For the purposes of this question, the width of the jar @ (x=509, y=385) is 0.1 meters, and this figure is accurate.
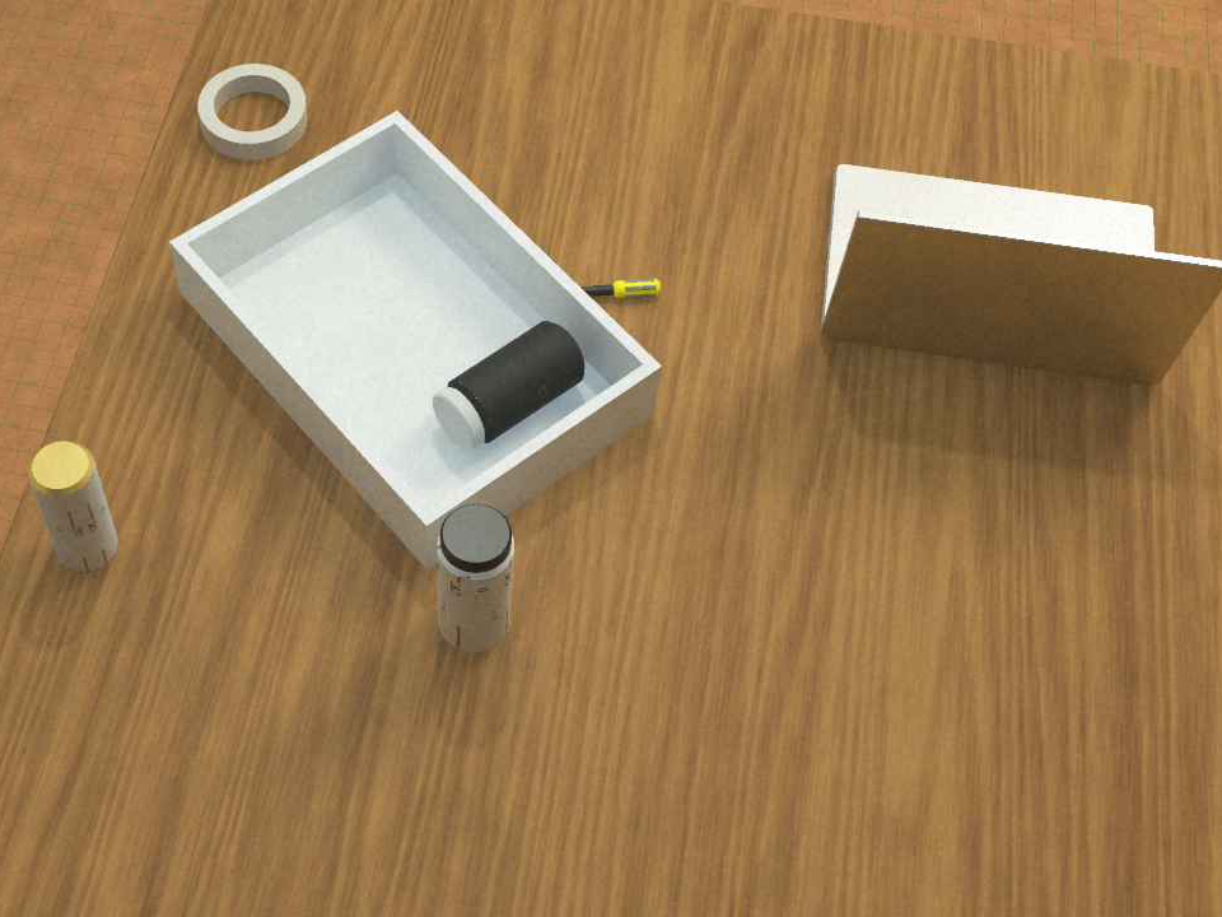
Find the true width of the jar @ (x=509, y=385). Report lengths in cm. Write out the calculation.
Actual size = 10.0 cm, as given
No estimate is needed, so the answer is 10.0 cm.
